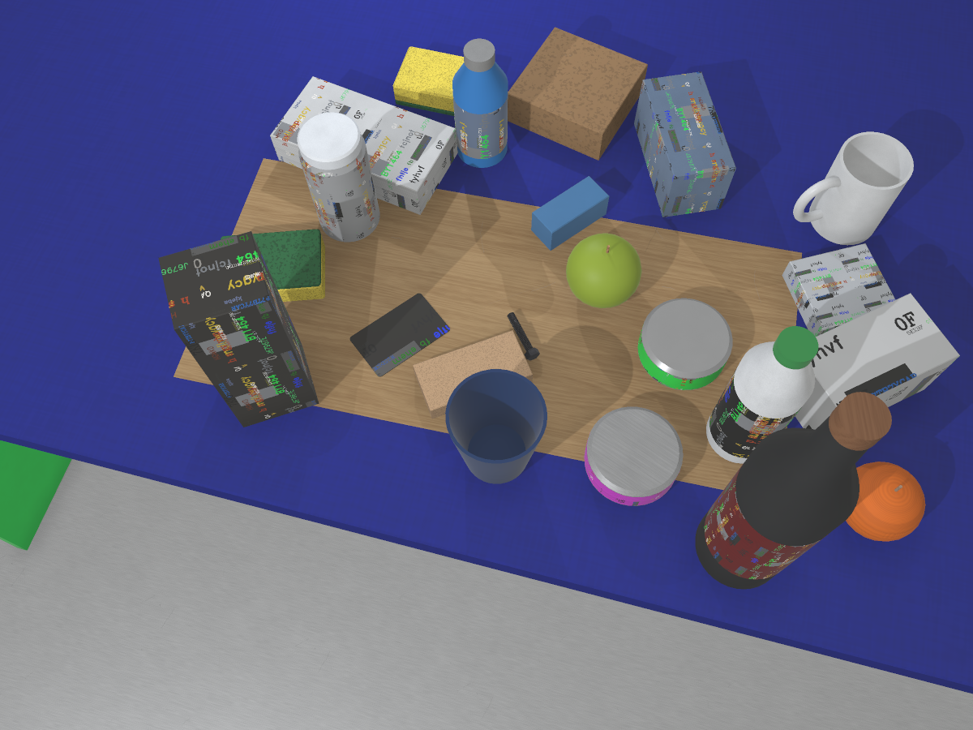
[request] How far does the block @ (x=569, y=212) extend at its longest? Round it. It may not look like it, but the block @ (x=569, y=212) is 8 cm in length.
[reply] 8 cm
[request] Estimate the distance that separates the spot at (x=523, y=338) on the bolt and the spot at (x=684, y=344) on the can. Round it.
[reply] about 15 cm
